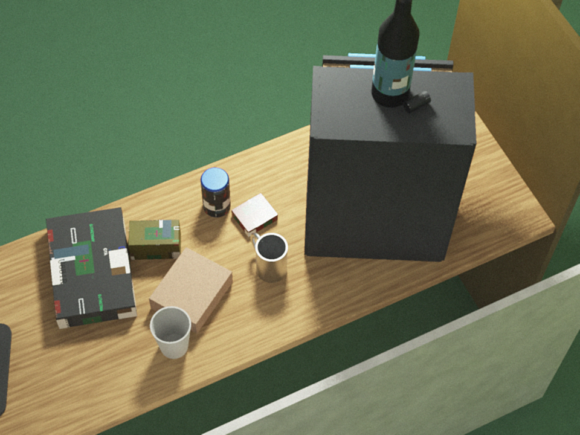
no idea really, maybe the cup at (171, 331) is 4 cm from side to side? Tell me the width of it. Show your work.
Distance ≈ 249.4 cm
Endpoints: (151, 332), (189, 332)
Size in the image = 189 - 151 = 38 px
Focal length ≈ 1150 px
Actual size = distance · size in the image / focal length = 249.4 · 38 / 1150 = 8.2 cm
